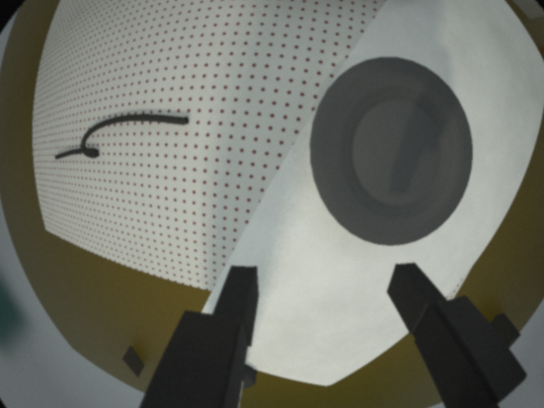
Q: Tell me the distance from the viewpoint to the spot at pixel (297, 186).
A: 6.3 in
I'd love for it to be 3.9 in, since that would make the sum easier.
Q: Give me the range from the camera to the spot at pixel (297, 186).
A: 6.3 in
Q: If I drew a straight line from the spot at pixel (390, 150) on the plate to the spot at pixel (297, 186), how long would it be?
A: 3.1 in
